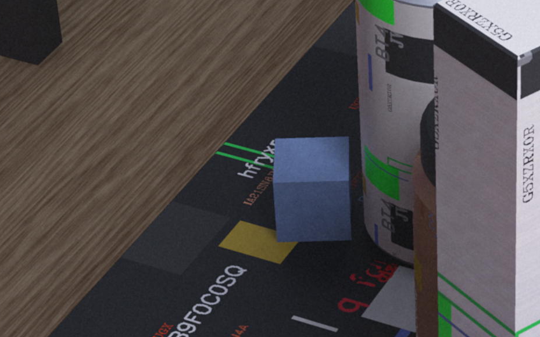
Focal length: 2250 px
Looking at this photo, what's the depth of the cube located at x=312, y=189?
83.6 cm
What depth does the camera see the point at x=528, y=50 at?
58.2 cm
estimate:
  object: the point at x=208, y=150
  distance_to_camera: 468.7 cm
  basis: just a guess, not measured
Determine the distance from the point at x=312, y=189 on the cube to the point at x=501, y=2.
24.5 cm
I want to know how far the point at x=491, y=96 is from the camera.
59.7 cm
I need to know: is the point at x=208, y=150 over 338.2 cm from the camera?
no
